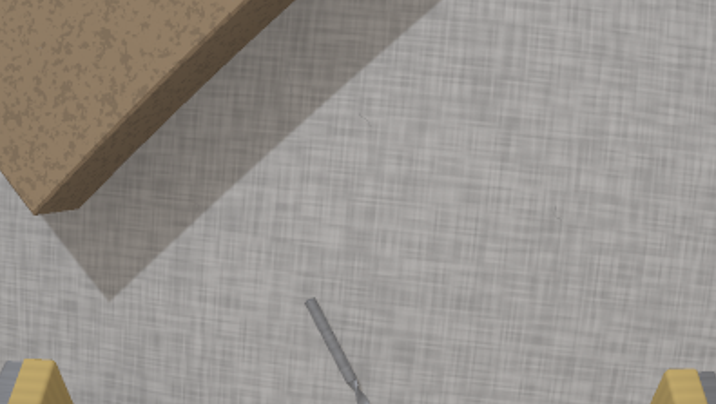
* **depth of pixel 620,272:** 19.7 cm.
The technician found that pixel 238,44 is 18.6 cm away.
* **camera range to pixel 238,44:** 18.6 cm.
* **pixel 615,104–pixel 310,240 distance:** 8.1 cm.
